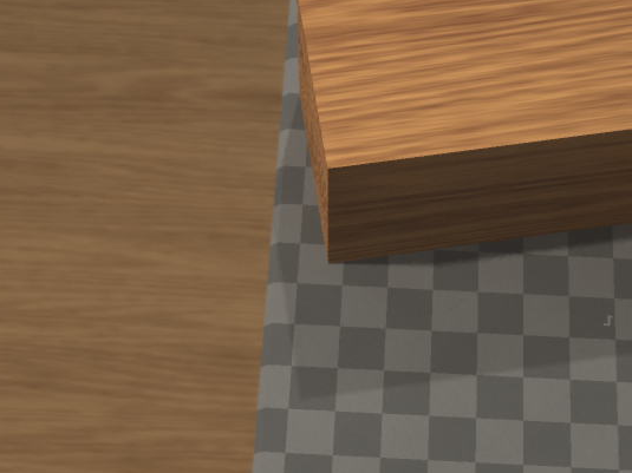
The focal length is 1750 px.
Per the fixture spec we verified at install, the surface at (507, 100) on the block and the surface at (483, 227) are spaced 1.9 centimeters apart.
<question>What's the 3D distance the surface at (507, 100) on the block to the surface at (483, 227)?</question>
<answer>1.9 centimeters</answer>
